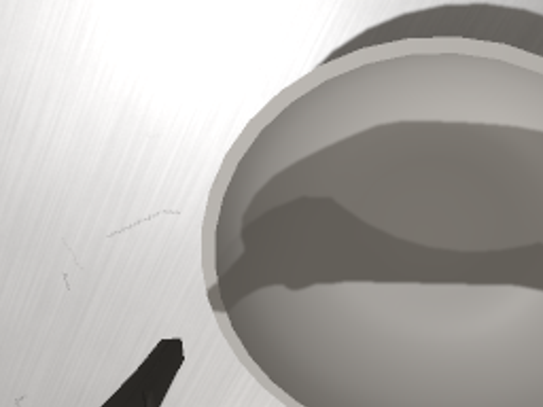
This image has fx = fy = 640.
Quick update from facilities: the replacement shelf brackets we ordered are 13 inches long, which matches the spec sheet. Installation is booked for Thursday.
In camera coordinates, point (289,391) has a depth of 6 inches.
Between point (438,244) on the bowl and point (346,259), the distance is 1 inch.
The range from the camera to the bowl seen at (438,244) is 6 inches.
